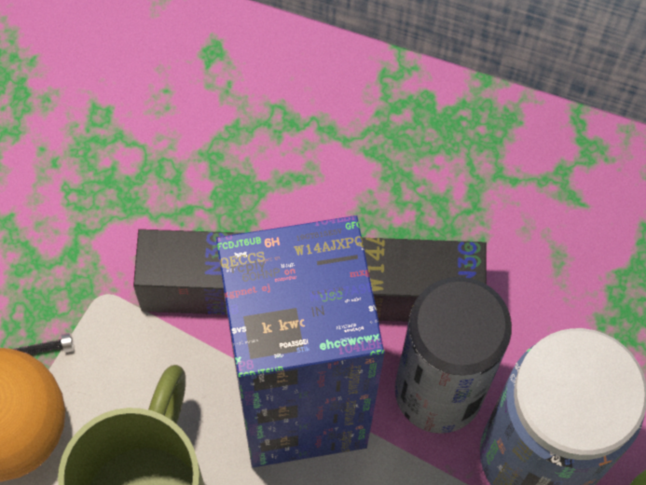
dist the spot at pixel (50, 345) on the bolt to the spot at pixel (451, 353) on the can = 0.26 m
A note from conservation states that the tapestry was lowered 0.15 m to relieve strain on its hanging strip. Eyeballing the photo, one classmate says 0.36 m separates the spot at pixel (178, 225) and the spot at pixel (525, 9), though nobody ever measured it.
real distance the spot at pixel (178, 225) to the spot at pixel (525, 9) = 0.33 m
